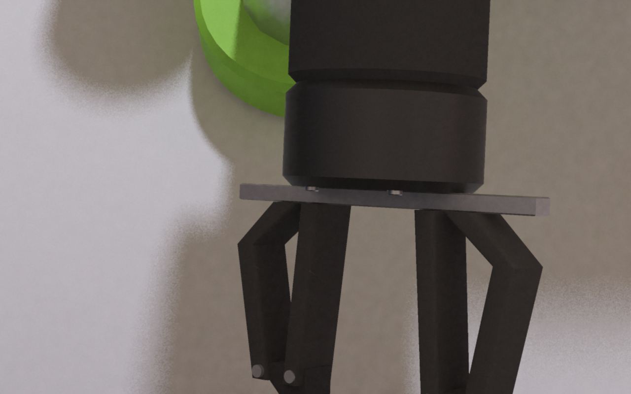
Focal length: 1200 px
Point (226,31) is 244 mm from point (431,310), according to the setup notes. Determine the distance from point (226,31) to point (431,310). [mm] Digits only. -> 244
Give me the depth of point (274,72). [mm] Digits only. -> 490
